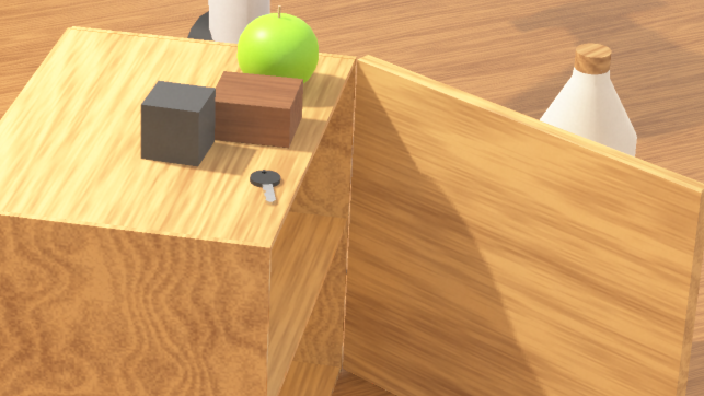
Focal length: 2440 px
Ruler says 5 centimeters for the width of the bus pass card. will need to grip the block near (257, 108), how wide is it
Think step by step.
Depth ≈ 190.3 cm
Edges: (216, 105), (301, 114)
Size in pixels = √((301 - 216)² + (114 - 105)²) = 85 px
Actual size = depth × size in pixels / focal length = 190.3 × 85 / 2440 = 6.6 cm
